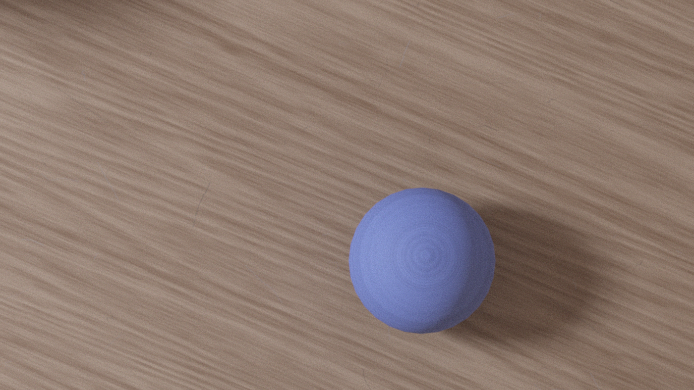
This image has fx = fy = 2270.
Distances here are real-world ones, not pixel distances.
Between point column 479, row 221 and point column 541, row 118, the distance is 5.9 cm.
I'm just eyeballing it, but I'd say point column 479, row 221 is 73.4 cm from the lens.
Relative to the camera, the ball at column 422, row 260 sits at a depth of 74 cm.
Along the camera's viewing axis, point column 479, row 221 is 75.6 cm out.
